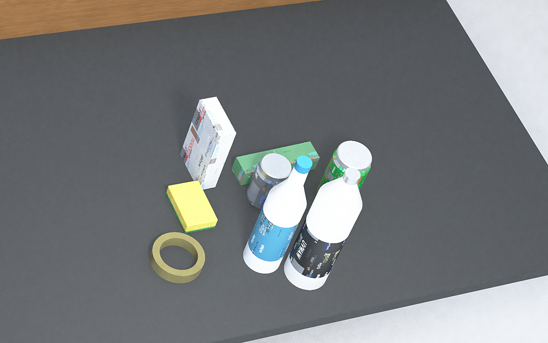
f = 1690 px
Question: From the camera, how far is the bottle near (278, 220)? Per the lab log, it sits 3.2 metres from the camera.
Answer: 3.2 metres

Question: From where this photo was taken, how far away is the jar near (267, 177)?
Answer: 3.4 metres

